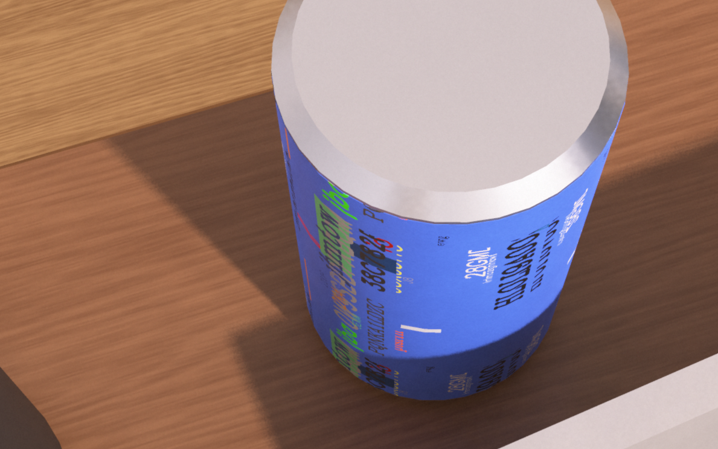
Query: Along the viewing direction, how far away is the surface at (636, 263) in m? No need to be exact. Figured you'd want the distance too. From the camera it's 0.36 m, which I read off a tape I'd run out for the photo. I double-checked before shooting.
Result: No need to estimate: it's 0.36 m.
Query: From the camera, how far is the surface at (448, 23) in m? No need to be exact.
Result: The camera is 0.25 m from the surface at (448, 23).
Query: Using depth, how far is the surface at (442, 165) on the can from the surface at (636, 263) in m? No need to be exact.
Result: Straight line: 0.14 m.
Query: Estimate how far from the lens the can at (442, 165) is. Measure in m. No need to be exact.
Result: It's 0.24 m away.
